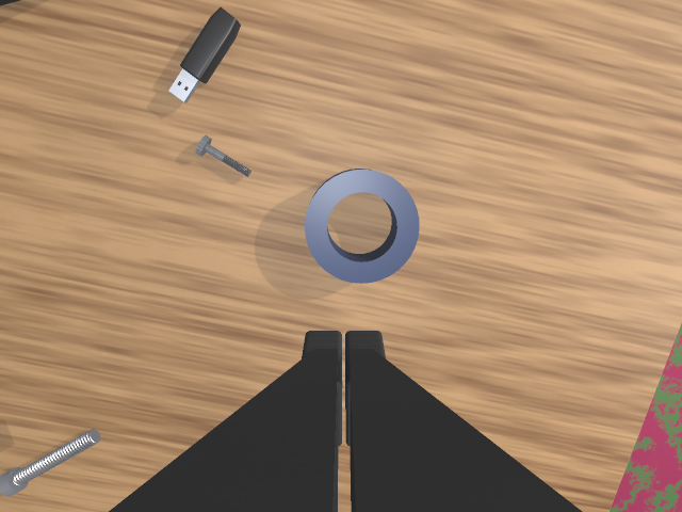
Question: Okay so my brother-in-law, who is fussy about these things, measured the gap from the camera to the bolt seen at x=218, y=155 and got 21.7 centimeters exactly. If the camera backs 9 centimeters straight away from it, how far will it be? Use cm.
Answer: 30.7 centimeters

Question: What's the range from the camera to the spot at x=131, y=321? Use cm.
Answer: about 23.9 centimeters

